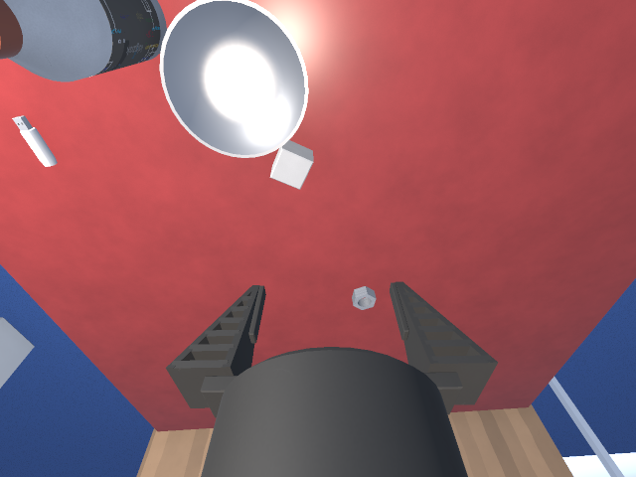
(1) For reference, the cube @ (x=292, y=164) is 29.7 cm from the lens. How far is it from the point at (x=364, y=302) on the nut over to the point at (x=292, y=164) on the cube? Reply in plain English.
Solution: I get 26.3 cm.
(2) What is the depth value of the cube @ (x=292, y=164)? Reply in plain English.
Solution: It's 29.7 cm away.
